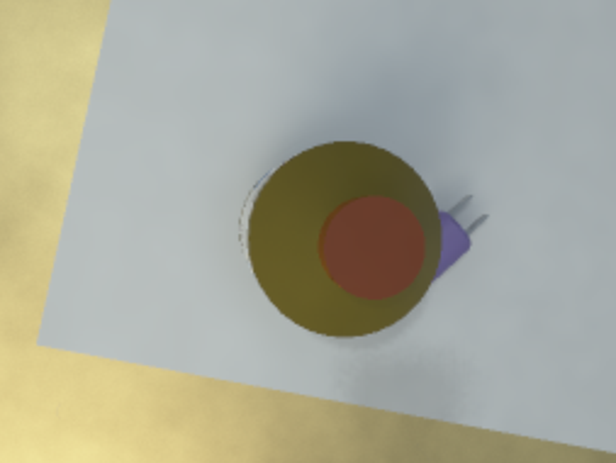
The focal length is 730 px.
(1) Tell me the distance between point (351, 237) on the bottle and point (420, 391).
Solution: 18 centimeters
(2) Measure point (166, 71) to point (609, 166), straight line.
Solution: 23 centimeters
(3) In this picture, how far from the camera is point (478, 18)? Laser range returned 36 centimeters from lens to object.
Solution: 36 centimeters
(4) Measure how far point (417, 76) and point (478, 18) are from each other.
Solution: 4 centimeters
